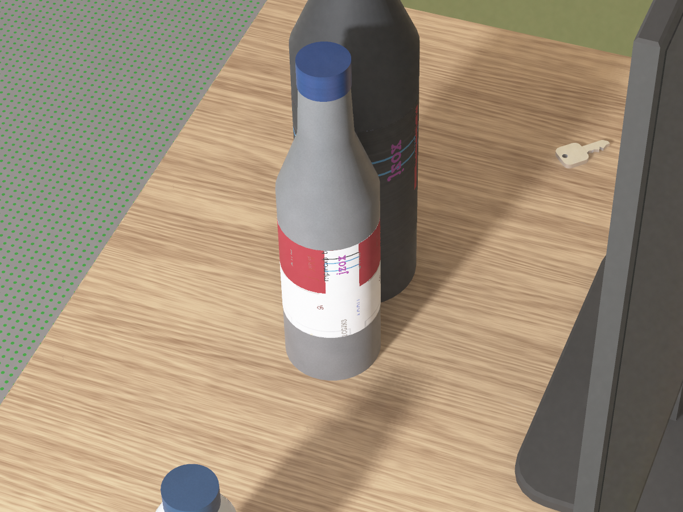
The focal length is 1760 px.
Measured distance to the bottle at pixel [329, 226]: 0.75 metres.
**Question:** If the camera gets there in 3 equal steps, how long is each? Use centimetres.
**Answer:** 25 centimeters

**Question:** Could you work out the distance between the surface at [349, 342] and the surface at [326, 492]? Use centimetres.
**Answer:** 7.1 centimeters

